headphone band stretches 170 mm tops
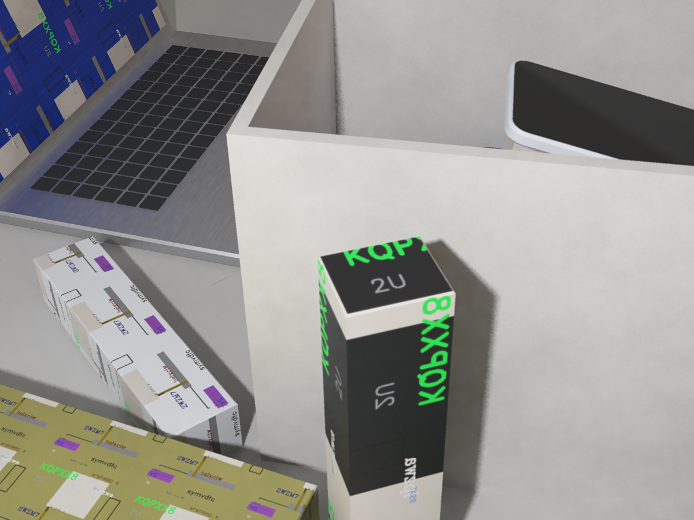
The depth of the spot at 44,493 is 484 mm.
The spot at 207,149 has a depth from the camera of 815 mm.
